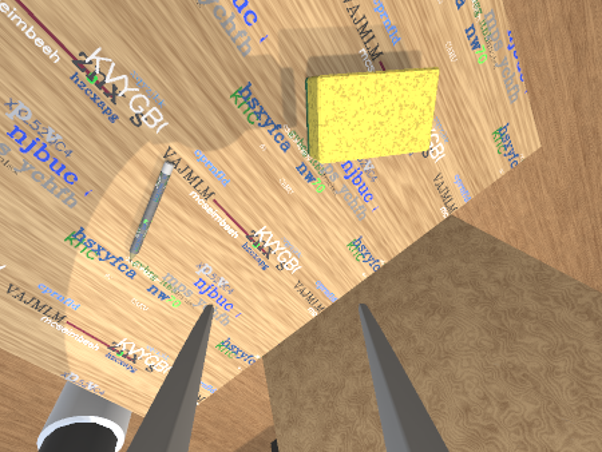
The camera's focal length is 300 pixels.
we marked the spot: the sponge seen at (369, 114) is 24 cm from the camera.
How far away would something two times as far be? 48 cm.
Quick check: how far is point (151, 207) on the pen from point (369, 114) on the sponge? 20 cm.
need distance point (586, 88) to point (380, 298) 119.1 cm.
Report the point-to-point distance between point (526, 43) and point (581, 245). 105.5 cm.
